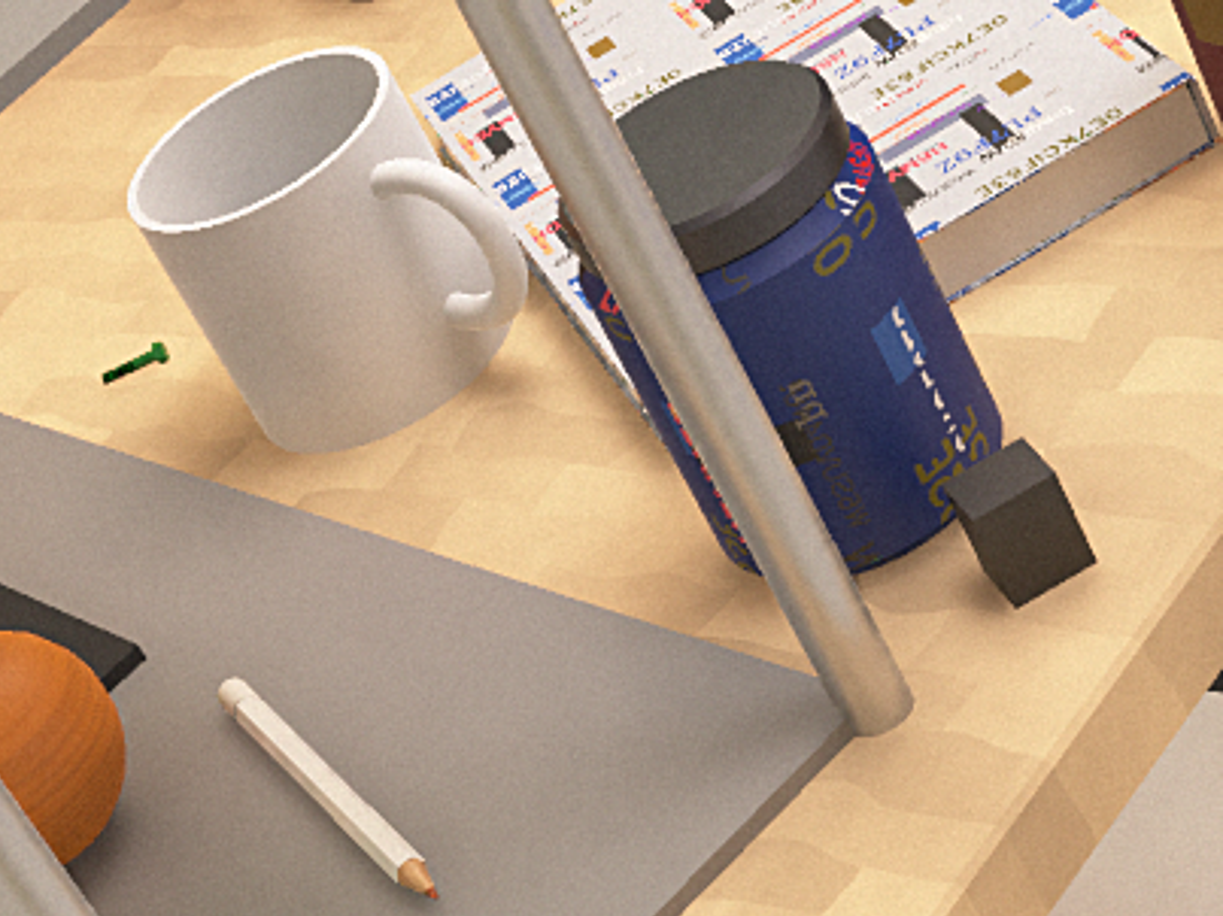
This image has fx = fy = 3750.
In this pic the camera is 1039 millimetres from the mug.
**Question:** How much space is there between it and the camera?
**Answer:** Depth: 1039 millimetres.

